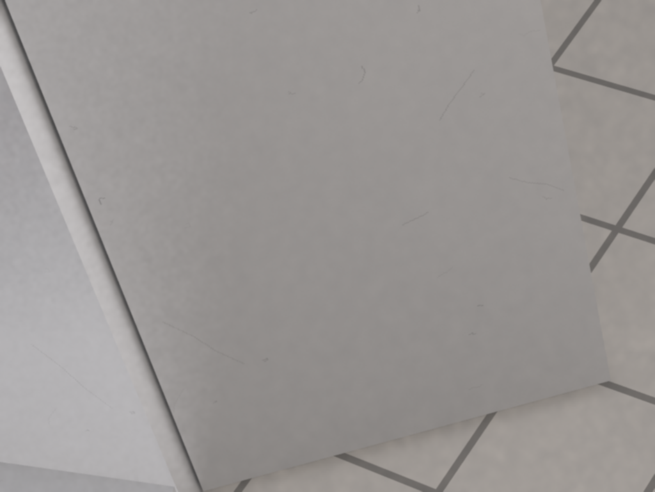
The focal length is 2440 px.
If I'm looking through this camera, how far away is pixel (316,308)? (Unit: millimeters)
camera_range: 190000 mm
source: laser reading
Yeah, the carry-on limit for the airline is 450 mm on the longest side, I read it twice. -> It looks closer to 656 mm, so I'd double-check that 190000 mm.
